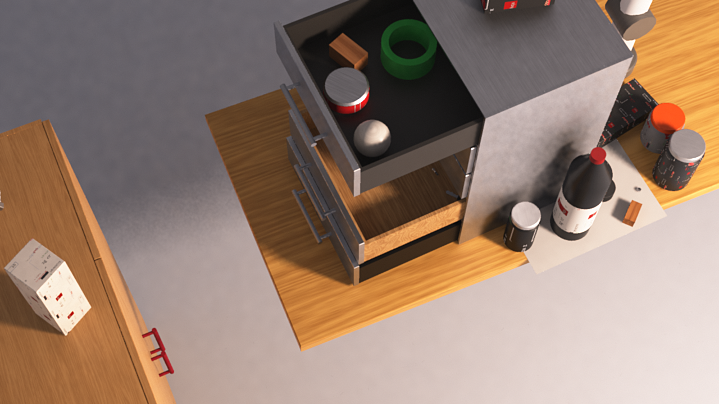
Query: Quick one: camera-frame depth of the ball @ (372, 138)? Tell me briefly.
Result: I'd say 196 cm.
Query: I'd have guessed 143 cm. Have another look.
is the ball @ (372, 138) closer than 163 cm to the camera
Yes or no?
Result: No
